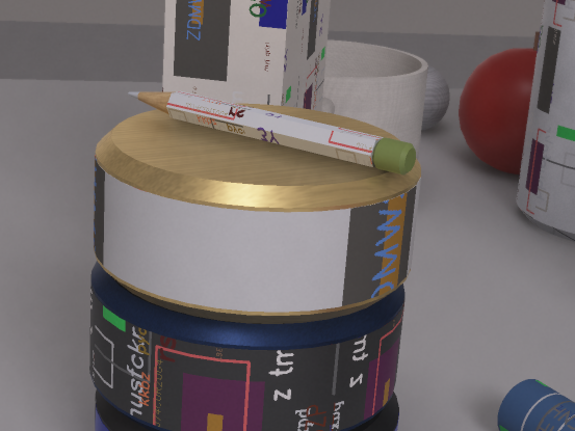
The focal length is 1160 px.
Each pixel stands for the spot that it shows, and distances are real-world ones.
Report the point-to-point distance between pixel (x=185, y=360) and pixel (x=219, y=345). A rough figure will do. Roughly 0.01 m.
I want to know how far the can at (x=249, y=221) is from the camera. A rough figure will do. 0.27 m, roughly.
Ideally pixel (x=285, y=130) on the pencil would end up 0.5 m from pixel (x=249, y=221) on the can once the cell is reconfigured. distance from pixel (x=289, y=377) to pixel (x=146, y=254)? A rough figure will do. Close to 0.05 m.
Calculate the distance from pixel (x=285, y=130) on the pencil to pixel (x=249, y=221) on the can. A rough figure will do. That's roughly 0.04 m.
